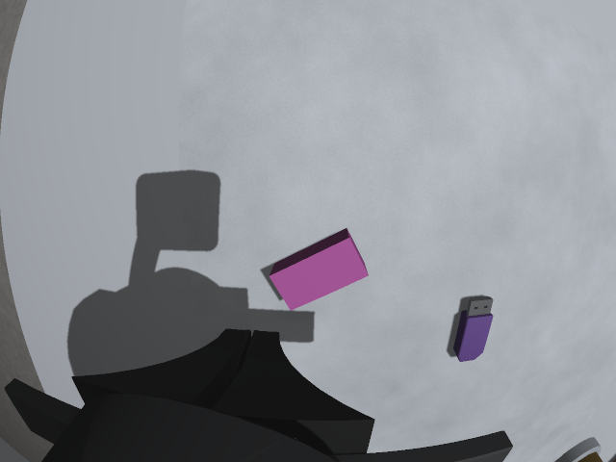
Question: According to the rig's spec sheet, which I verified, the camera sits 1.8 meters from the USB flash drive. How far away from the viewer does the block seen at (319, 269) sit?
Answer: Estimated at 0.127 meters.

